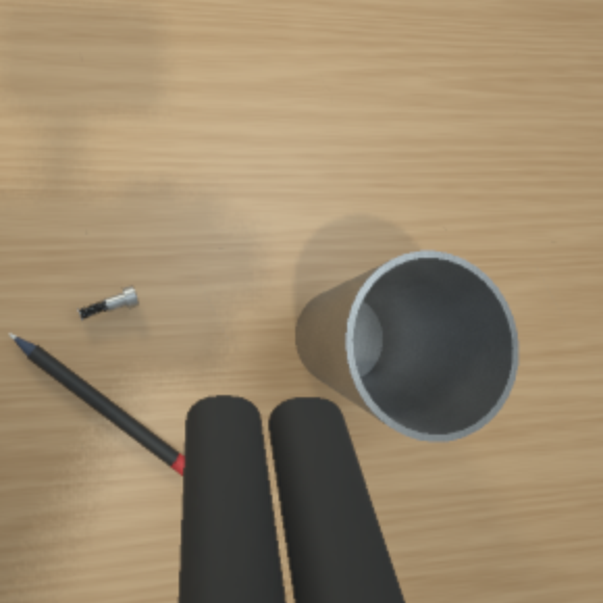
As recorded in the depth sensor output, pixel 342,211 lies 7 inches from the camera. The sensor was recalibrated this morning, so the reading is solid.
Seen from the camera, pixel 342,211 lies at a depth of 7 inches.
